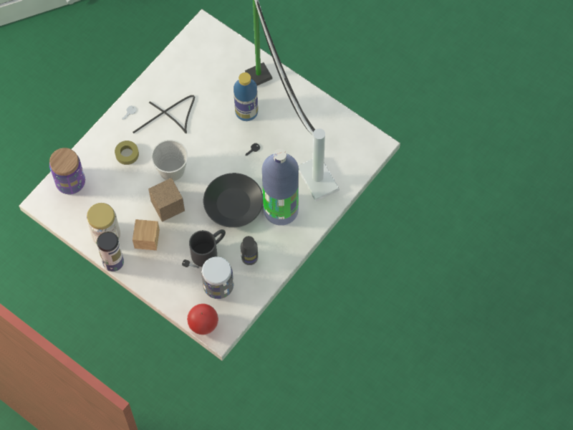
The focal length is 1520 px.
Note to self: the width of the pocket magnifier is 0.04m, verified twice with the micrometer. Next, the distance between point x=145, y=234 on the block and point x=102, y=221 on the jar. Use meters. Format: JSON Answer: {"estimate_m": 0.12}
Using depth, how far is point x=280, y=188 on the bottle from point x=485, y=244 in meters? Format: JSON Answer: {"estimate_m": 1.16}
